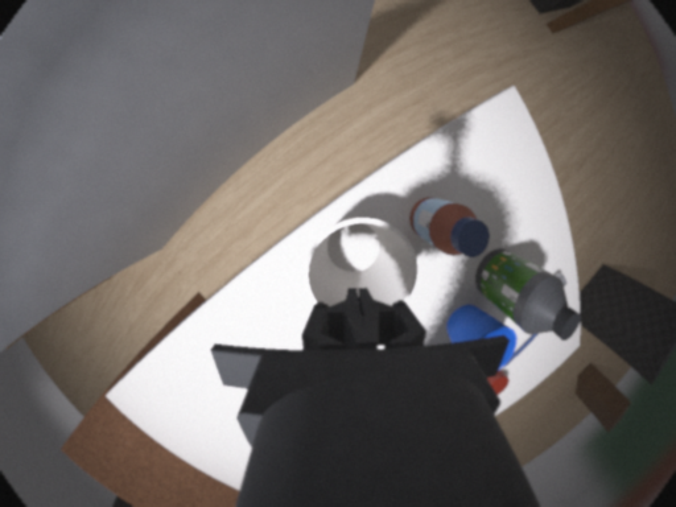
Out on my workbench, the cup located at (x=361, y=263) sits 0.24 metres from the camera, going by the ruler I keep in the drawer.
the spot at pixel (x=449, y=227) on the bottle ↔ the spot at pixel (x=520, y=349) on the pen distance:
0.28 metres
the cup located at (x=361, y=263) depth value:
0.24 metres
